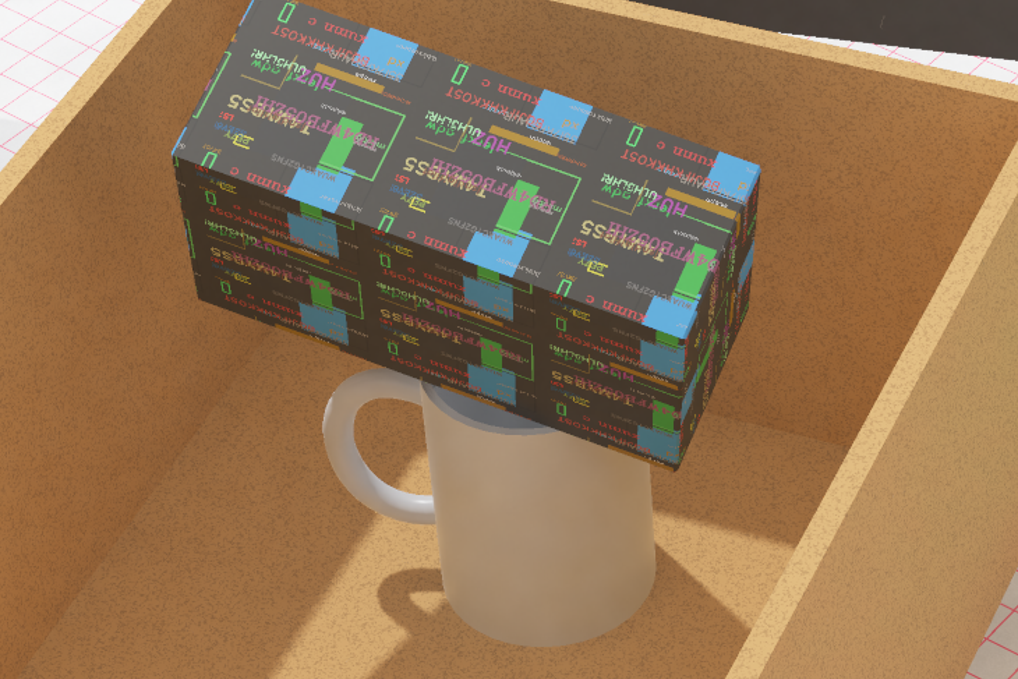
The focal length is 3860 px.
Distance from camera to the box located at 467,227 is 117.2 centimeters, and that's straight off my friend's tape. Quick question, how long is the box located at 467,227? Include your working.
Distance from the camera ~ 117.2 cm (as stated)
Endpoints: (186, 126), (739, 327)
Apparent size = sqrt((739 - 186)**2 + (327 - 126)**2) = 588 px
Real size = distance from the camera * apparent size / focal length = 117.2 * 588 / 3860 = 17.9 cm
